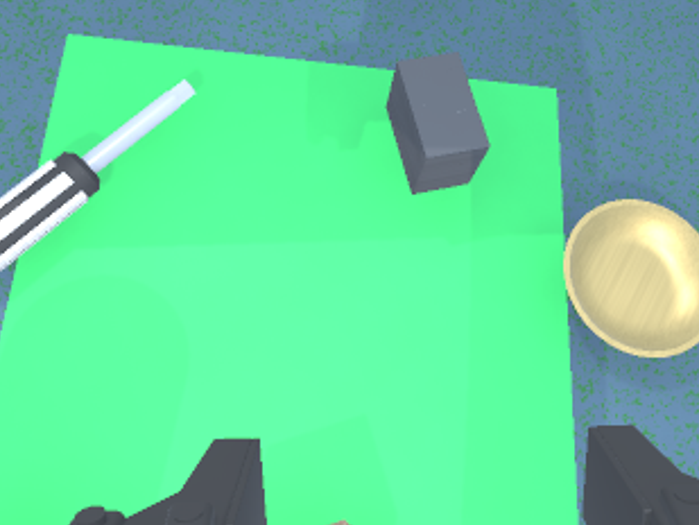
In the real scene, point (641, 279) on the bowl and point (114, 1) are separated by 311 mm, point to point.
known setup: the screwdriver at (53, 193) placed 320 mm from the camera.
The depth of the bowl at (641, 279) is 352 mm.
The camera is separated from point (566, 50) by 402 mm.
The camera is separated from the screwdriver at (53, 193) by 320 mm.
